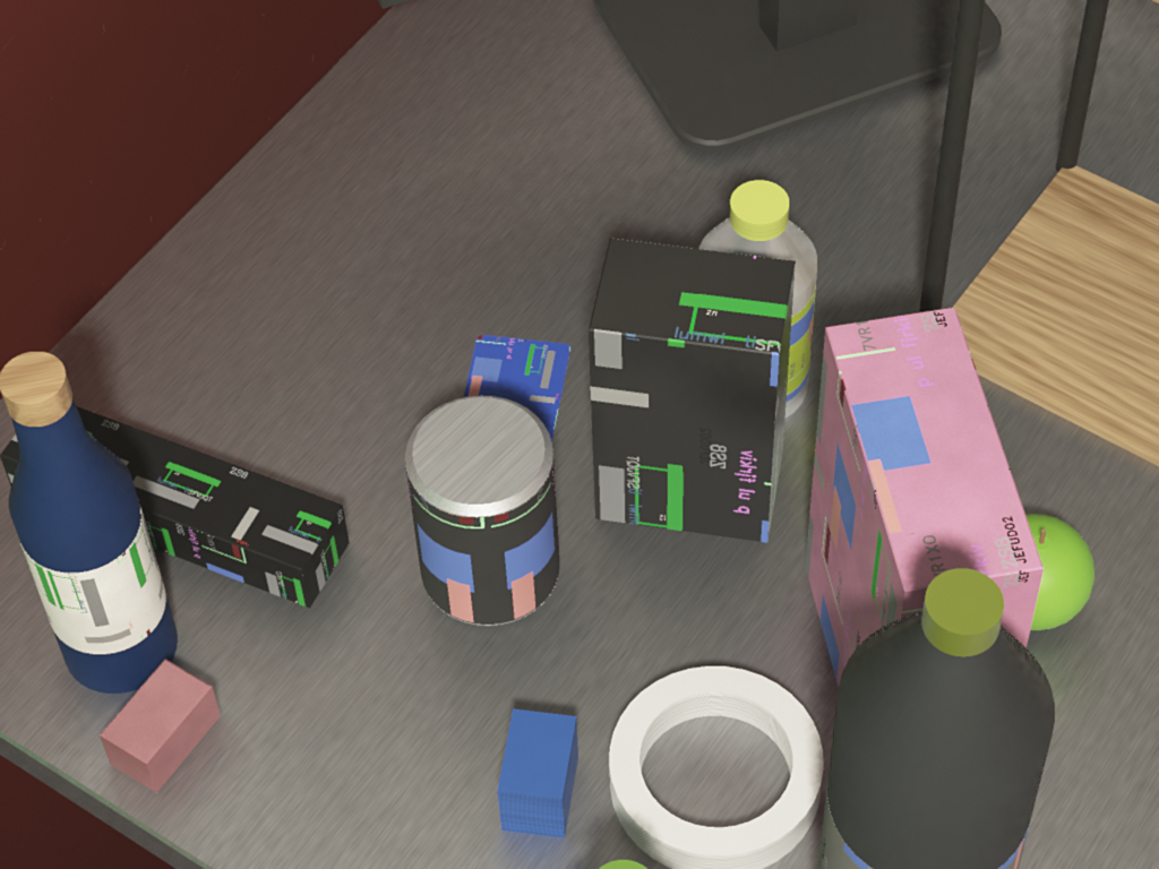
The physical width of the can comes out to 0.07 m.
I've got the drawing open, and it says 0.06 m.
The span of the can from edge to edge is 0.06 m.
